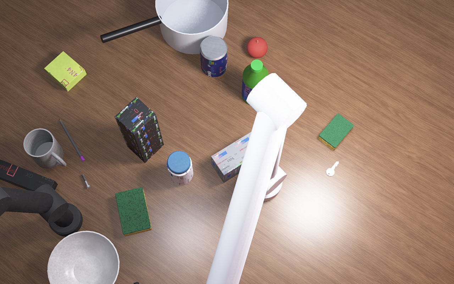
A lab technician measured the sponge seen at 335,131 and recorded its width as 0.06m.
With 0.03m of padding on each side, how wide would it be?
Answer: 0.12m.
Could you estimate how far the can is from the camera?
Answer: 1.76m.
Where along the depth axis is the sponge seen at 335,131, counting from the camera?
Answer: 1.78m.
